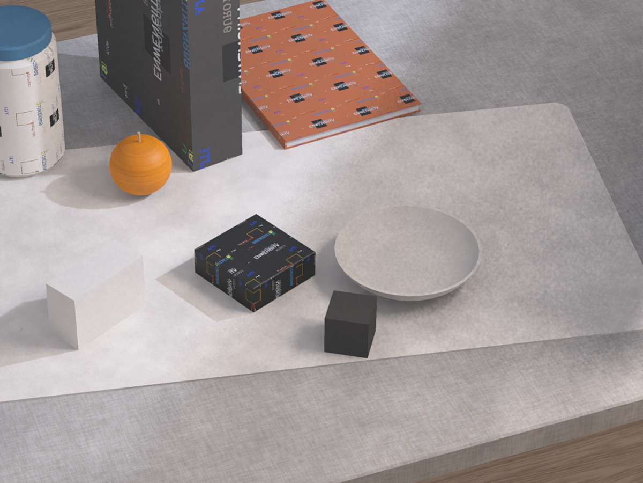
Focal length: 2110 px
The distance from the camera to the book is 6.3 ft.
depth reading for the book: 6.3 ft
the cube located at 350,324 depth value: 5.3 ft
